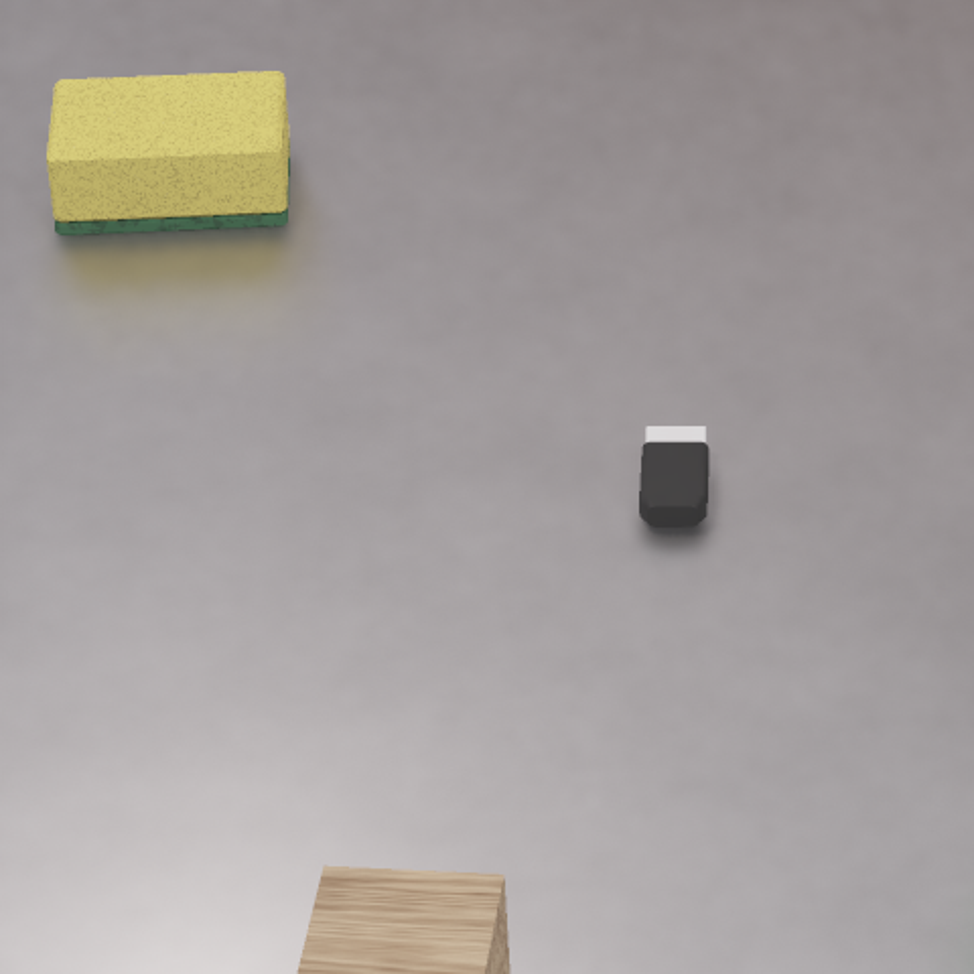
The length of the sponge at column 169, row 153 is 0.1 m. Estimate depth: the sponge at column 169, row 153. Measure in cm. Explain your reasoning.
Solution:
Actual span = 10.0 cm (given)
Edges: (47, 158), (288, 148)
Span in pixels = sqrt((288 - 47)^2 + (158 - 148)^2) = 241 px
Focal length ≈ 4800 px
Depth = focal length * actual span / span in pixels = 4800 * 10.0 / 241 = 199.2 cm
